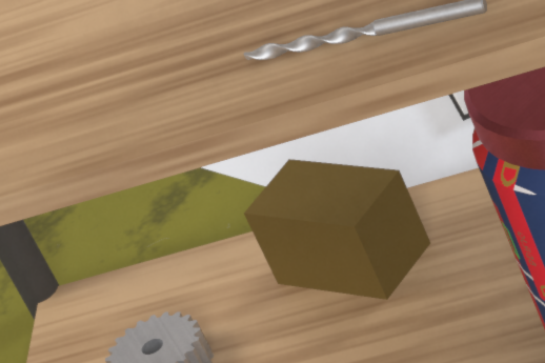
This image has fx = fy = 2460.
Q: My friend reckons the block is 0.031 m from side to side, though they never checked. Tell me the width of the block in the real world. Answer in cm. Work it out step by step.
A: Distance from the camera ≈ 85.1 cm
Endpoints: (330, 290), (343, 165)
Size in the image = √((343 − 330)² + (290 − 165)²) = 126 px
Physical size = distance from the camera × size in the image ÷ focal length = 85.1 × 126 ÷ 2460 = 4.4 cm
